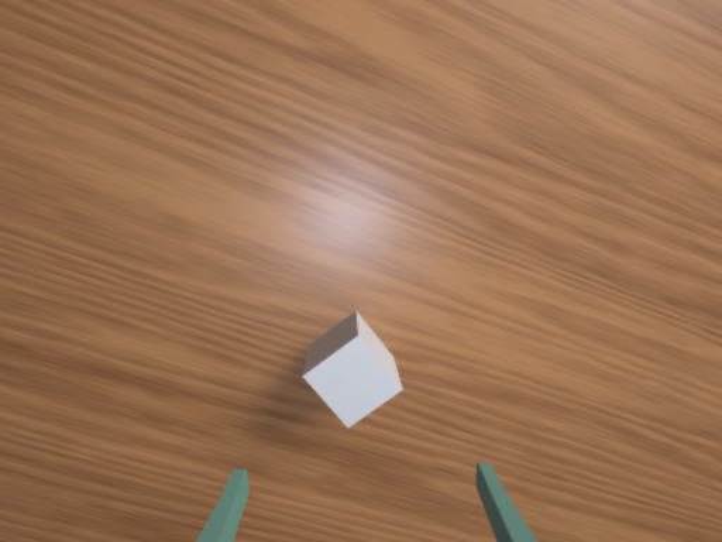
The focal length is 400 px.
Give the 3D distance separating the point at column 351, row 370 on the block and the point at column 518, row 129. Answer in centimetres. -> 14.7 cm
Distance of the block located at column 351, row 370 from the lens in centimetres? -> 18.9 cm
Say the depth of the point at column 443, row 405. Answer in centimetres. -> 23.6 cm
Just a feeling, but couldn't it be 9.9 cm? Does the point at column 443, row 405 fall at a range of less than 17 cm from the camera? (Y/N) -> N
